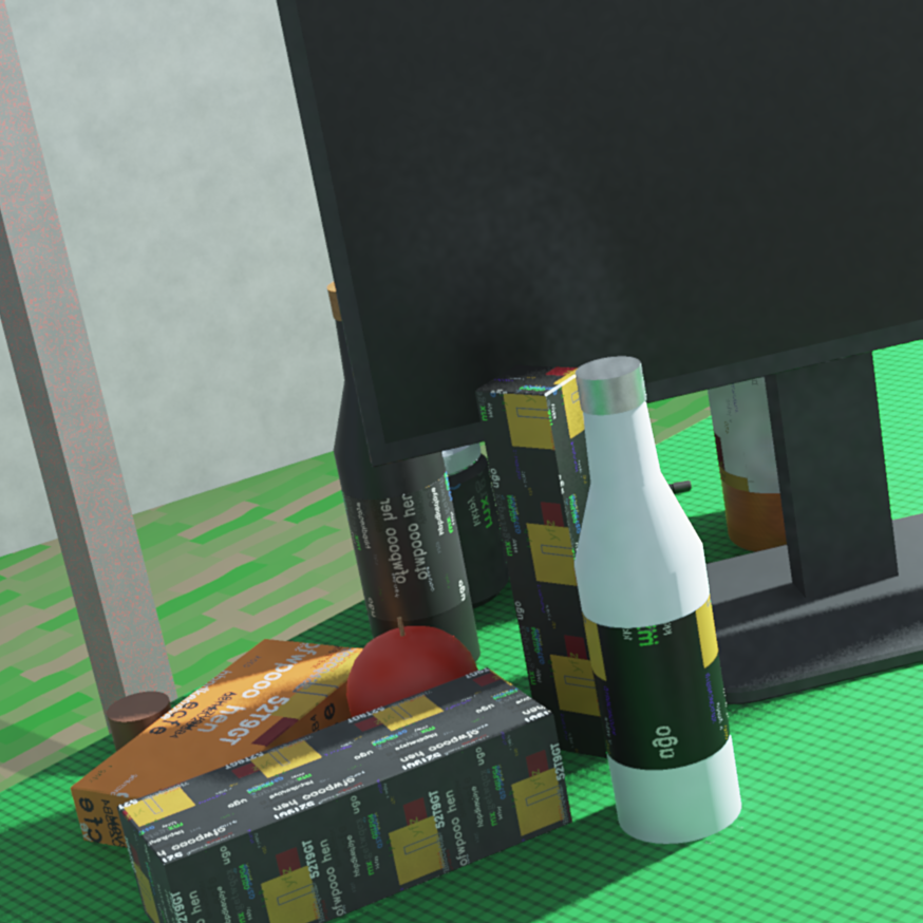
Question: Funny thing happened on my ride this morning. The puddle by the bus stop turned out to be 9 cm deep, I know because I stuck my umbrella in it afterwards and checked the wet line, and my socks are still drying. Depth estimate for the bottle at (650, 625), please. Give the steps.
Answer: Actual size ≈ 23.6 cm
Endpoints: (607, 358), (682, 842)
Size in pixels = sqrt((682 - 607)^2 + (842 - 358)^2) = 490 px
Focal length ≈ 2300 px
Depth = focal length * actual size / size in pixels = 2300 * 23.6 / 490 = 110.8 cm
